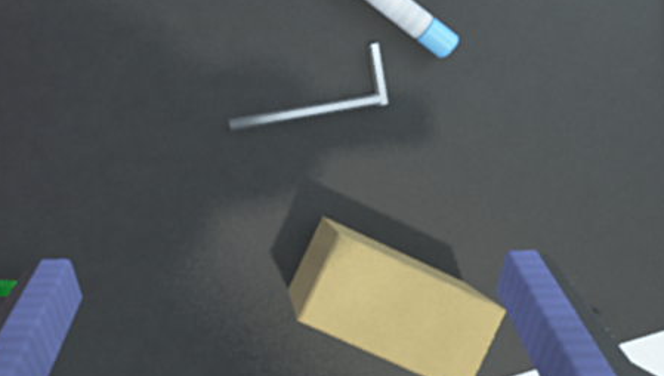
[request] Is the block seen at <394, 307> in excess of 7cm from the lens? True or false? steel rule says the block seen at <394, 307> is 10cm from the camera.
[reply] True.
